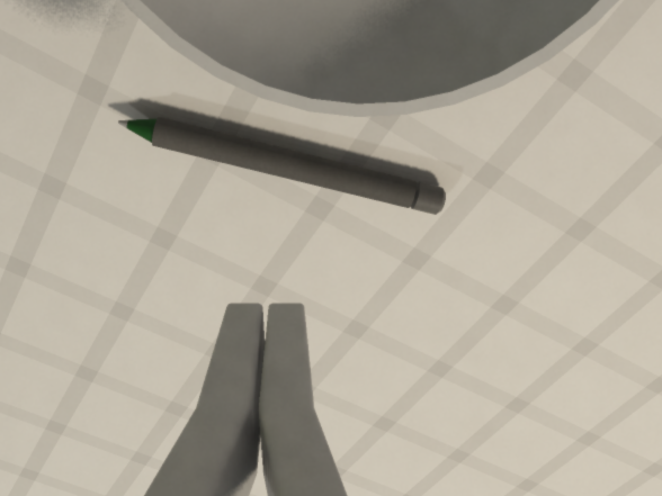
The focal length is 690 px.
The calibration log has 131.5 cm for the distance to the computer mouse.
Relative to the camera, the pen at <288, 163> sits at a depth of 17.7 cm.
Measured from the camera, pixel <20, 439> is 25.5 cm away.
